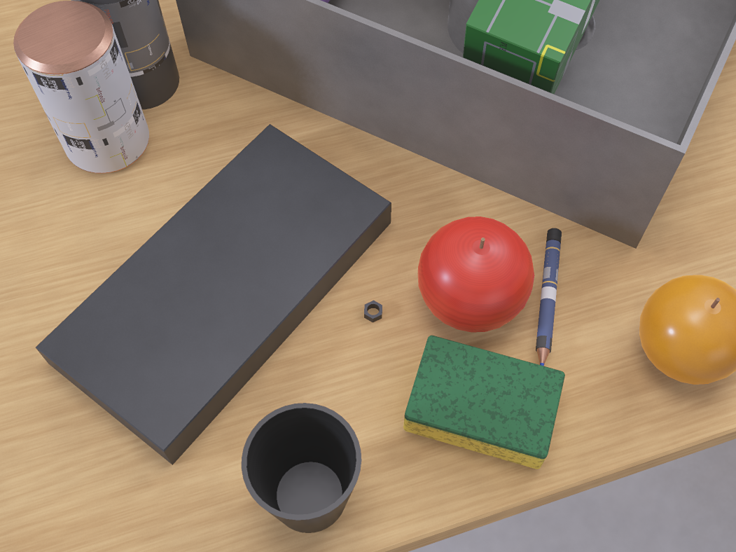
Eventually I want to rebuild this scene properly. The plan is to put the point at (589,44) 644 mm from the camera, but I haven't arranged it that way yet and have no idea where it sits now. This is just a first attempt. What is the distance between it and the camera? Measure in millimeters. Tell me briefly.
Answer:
Maybe 763 mm.
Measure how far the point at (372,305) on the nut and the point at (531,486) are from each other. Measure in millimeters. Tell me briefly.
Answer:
approx 167 mm
